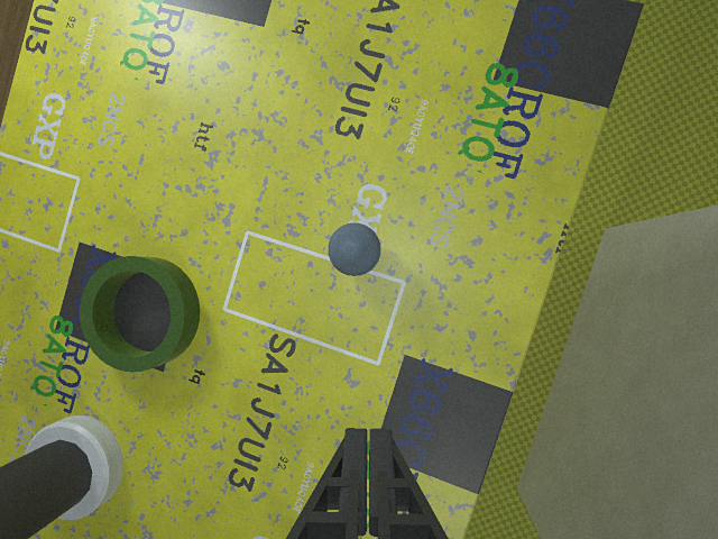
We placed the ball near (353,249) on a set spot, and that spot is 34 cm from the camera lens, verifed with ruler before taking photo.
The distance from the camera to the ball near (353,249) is 34 cm.
